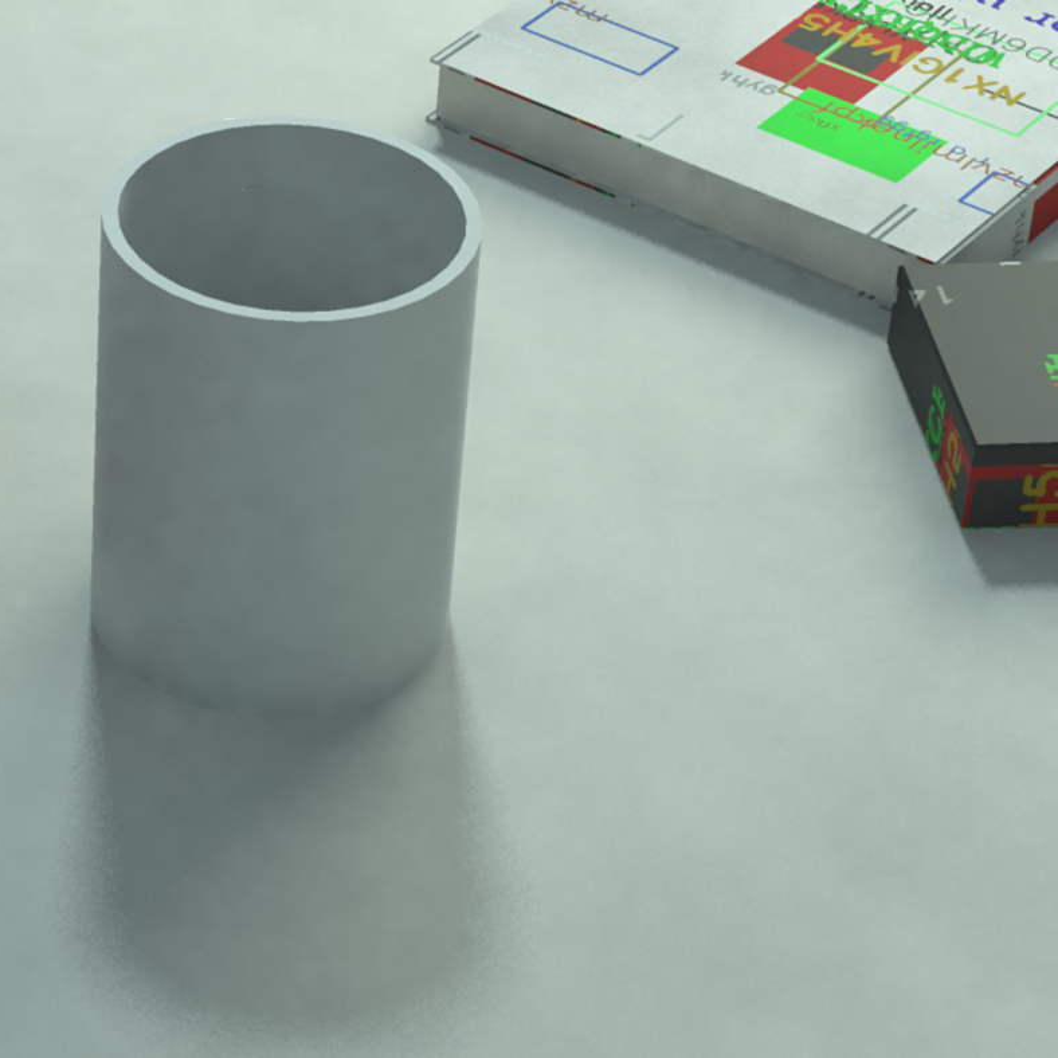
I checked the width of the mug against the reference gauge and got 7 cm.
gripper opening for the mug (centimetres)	7
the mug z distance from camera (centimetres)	84.7
